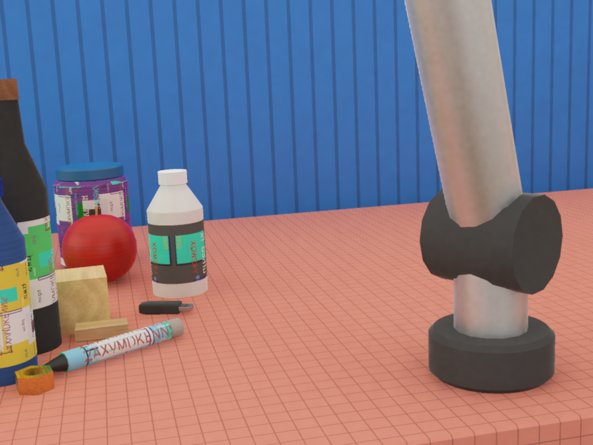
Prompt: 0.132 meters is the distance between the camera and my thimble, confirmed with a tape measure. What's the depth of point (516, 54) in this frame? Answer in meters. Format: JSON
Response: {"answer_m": 1.442}

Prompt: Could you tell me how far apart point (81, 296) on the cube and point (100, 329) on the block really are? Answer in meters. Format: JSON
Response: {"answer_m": 0.039}

